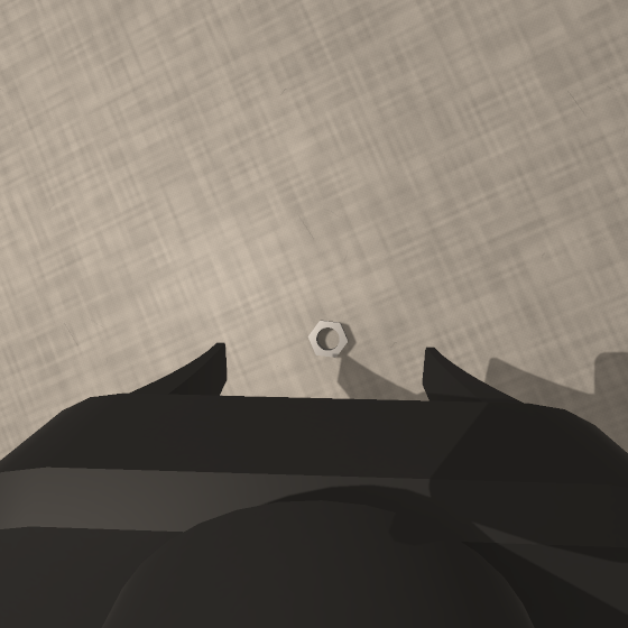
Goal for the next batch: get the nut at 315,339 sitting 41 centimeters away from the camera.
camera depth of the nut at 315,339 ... 22 centimeters
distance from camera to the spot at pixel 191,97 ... 23.8 centimeters
